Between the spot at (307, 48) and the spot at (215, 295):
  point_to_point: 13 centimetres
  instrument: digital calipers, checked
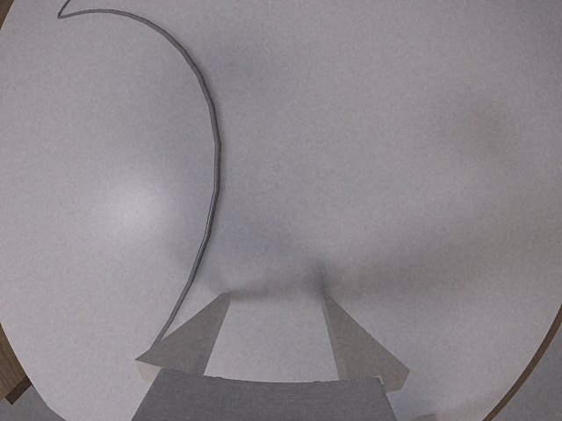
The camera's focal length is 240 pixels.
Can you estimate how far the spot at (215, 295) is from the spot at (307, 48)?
13 centimetres

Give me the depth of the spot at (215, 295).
11.4 centimetres

